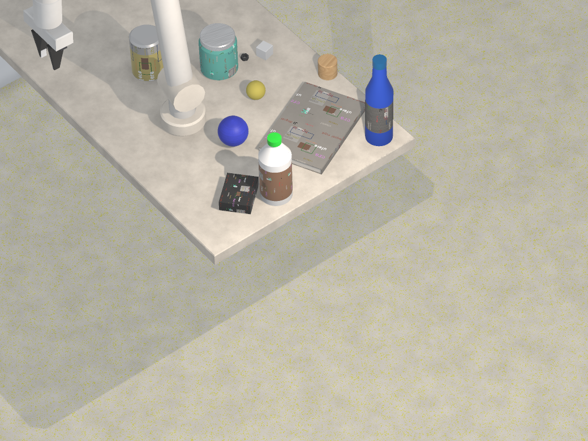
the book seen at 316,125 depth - 5.56 m
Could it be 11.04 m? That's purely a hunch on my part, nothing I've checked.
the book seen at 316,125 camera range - 5.56 m
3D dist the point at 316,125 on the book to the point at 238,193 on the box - 0.26 m
